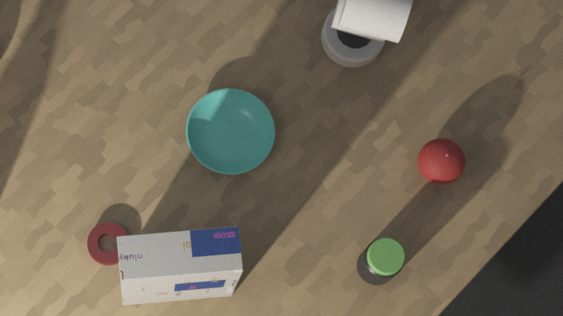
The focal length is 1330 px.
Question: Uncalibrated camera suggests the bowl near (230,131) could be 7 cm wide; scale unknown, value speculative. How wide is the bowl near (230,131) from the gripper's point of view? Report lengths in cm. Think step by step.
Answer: Distance from the camera ≈ 208.1 cm
Endpoints: (185, 131), (274, 131)
Apparent size = 274 − 185 = 89 px
Actual size = distance from the camera × apparent size ÷ focal length = 208.1 × 89 ÷ 1330 = 13.9 cm
